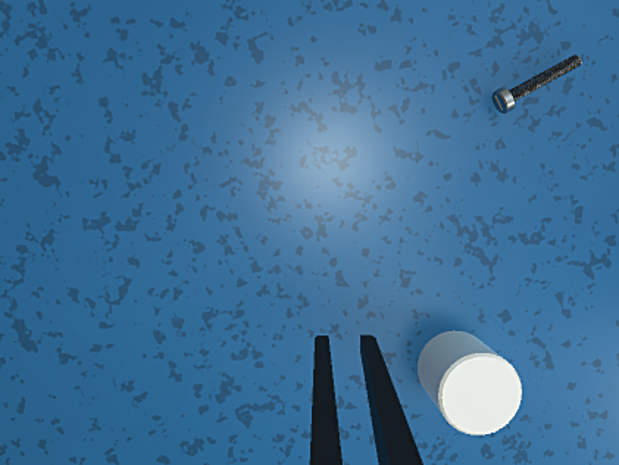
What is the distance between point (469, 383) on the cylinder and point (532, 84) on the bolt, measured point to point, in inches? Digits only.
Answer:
5
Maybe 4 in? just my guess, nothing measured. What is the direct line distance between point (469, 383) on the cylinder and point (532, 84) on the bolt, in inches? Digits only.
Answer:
5
